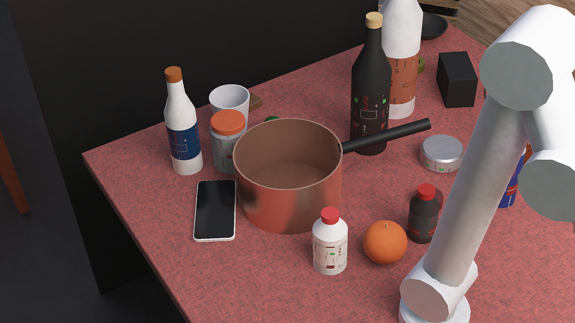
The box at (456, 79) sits 1.6 m from the camera.
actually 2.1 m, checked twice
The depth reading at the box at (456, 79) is 2.1 m.
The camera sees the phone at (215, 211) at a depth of 1.9 m.
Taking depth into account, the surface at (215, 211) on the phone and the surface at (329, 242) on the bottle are 0.4 m apart.
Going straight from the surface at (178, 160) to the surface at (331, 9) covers 1.1 m.
